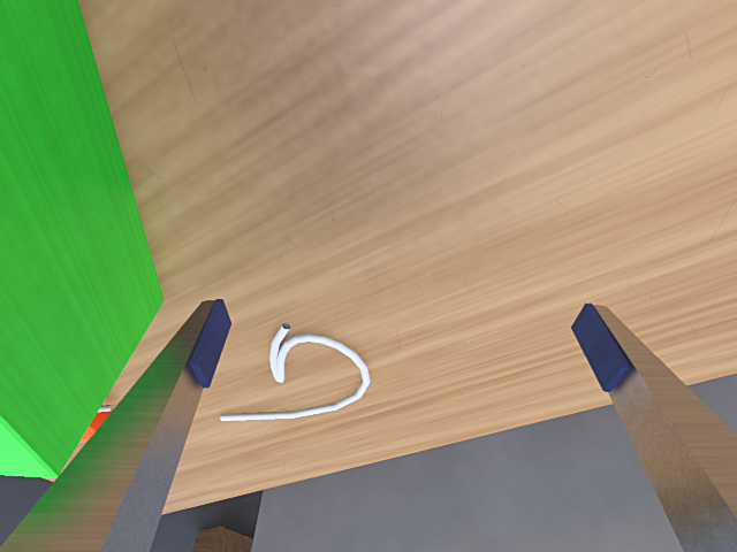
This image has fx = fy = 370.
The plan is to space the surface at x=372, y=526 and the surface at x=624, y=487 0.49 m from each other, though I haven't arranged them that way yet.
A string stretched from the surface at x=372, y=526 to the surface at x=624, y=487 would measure 0.294 m.
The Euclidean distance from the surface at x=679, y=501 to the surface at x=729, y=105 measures 0.149 m.
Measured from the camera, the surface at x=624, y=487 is 0.38 m away.
